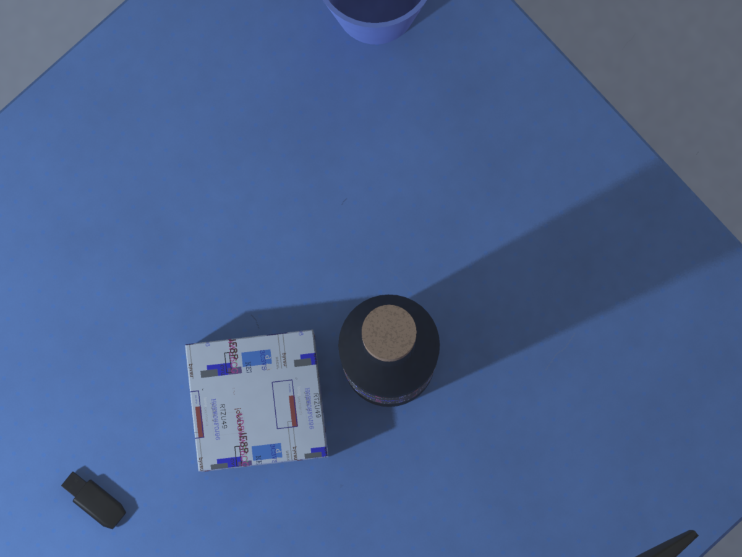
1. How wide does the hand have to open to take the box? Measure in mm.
83
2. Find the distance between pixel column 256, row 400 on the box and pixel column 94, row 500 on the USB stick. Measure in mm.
124
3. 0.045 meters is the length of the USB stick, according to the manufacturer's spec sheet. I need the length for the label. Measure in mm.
45
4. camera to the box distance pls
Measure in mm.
1415
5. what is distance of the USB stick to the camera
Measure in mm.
1429
